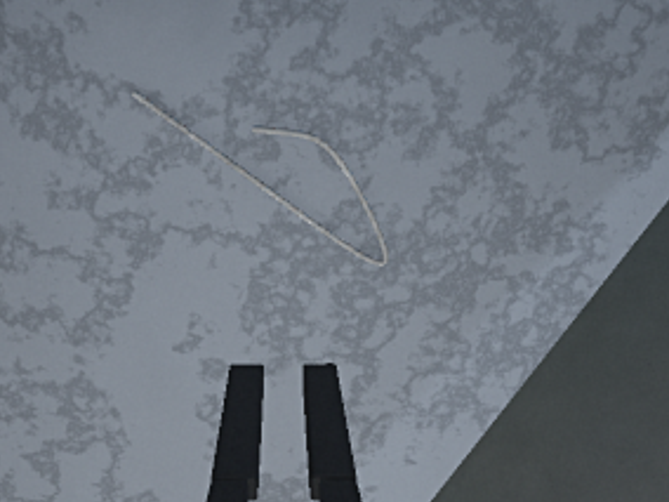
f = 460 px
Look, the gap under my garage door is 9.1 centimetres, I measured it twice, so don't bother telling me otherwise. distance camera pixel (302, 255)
approx. 37.8 centimetres
